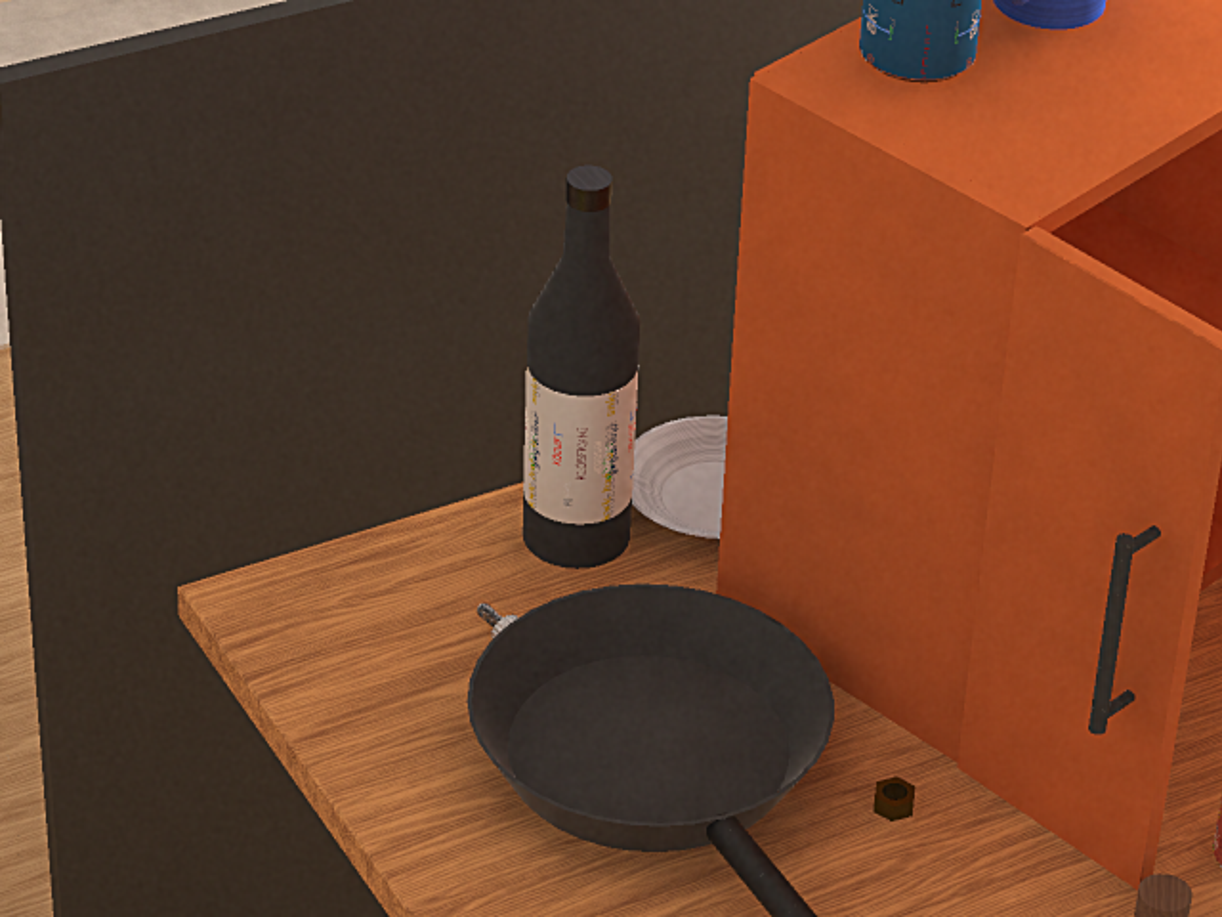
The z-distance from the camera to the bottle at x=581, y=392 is 257 cm.
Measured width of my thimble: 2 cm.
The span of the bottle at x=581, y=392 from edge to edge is 7 cm.
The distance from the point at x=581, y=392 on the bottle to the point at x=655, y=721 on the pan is 23 cm.
